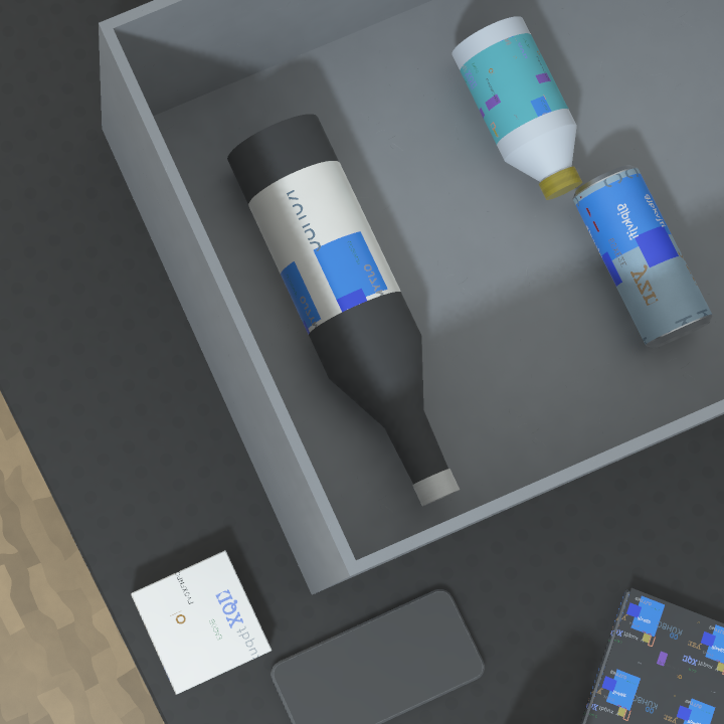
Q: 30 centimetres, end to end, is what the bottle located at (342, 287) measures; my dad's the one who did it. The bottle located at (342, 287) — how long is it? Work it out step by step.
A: Actual size ≈ 30.0 cm (your figure)
Answer: 30.0 cm
